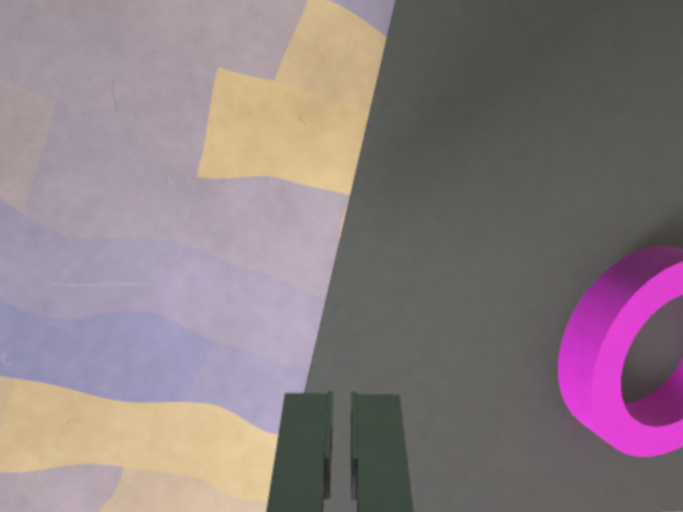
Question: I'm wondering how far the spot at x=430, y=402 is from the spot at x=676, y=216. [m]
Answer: Roughly 0.163 meters

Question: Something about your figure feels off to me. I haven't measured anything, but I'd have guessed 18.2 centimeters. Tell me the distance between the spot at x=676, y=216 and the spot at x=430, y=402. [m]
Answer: Roughly 0.163 meters

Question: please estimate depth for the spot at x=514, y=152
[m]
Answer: Roughly 0.24 meters

